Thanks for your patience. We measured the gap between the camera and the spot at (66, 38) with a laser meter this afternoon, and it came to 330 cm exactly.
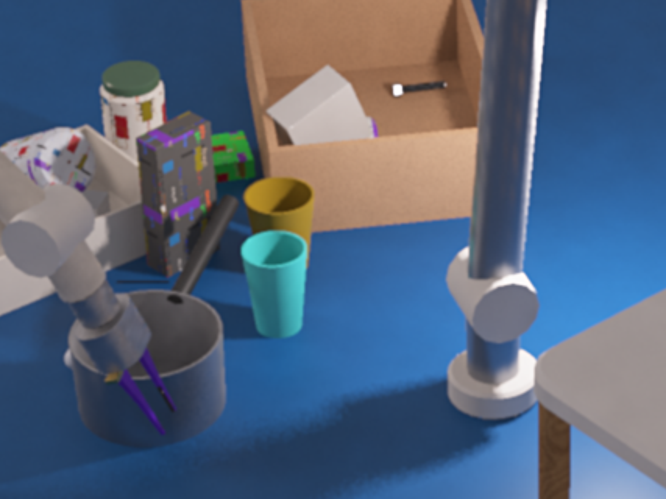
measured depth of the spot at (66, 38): 330 cm
